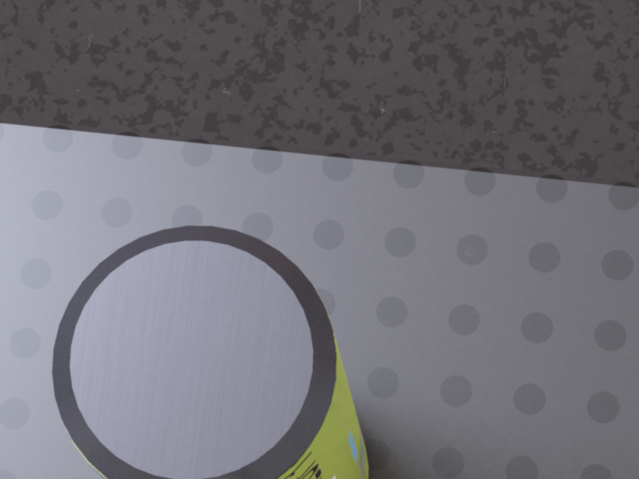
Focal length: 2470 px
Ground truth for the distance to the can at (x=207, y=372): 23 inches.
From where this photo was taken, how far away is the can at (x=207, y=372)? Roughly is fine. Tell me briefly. 23 inches.
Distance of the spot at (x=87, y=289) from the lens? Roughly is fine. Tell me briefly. The depth is 23 inches.
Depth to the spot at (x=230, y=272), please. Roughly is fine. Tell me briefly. 23 inches.
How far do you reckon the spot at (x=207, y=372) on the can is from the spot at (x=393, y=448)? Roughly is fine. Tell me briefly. It comes to 7 inches.
